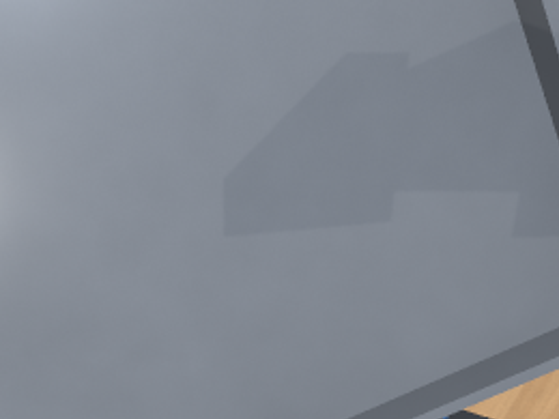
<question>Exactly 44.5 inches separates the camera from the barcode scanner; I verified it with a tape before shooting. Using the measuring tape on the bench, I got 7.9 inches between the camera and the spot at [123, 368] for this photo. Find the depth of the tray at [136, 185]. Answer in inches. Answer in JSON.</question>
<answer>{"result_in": 7.3}</answer>
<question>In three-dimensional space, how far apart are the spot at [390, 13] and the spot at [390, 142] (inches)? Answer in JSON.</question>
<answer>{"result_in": 1.5}</answer>
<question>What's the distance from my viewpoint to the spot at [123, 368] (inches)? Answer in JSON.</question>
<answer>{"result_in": 7.9}</answer>
